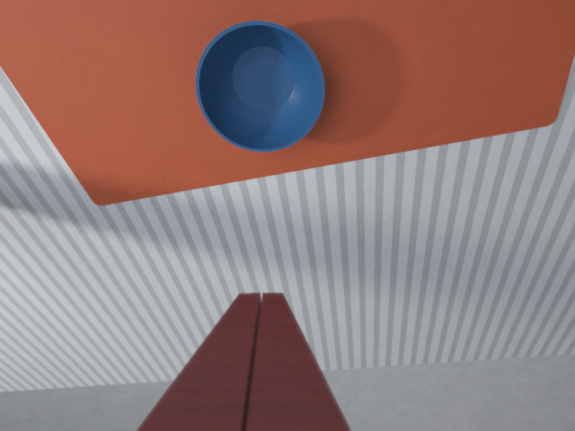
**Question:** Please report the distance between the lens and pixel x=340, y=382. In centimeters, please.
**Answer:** That's 190.9 cm.

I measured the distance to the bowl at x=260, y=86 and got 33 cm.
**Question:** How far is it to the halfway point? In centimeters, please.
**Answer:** Going by the figure you gave, it's 16.5 cm.

